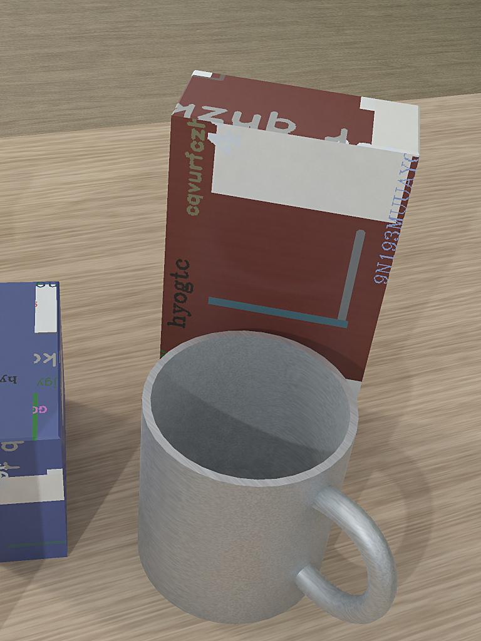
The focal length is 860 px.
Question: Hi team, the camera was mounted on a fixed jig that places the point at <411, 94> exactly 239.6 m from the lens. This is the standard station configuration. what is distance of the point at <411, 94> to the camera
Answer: It looks closer to 239.6 centimeters, so I'd double-check that 239.6 m.

